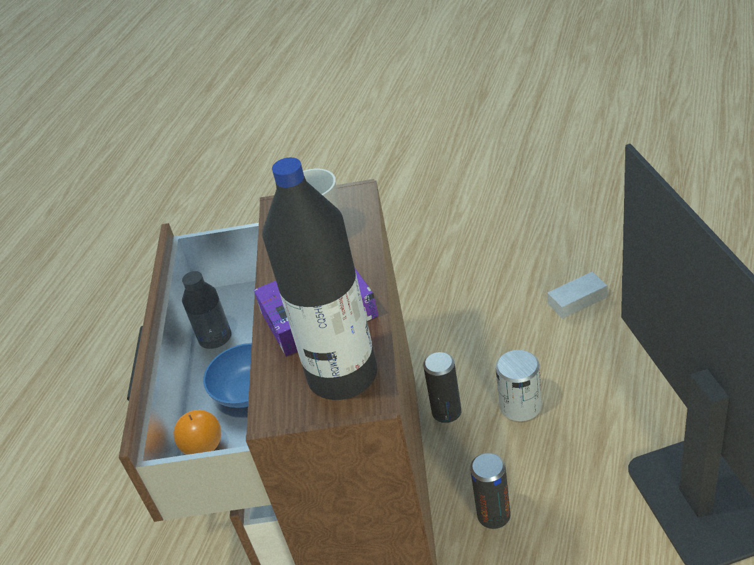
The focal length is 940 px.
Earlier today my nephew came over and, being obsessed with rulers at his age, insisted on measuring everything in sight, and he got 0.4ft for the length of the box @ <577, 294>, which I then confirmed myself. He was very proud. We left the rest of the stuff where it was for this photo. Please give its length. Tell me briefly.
Using the given value, 0.4ft.
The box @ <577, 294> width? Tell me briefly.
0.2ft
